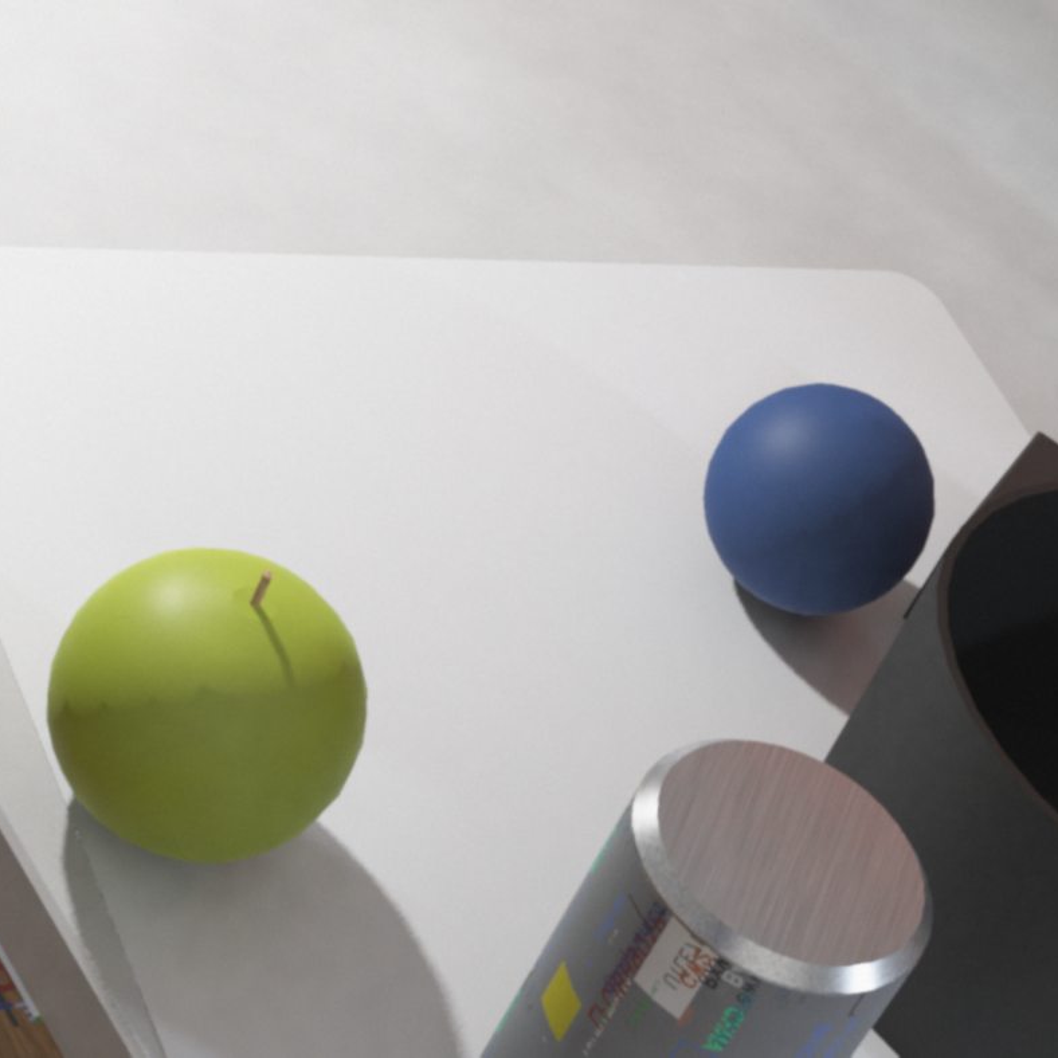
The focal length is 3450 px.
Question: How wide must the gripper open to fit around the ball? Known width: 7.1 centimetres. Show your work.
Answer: Physical size = 7.1 cm (as stated)
Answer: 7.1 cm
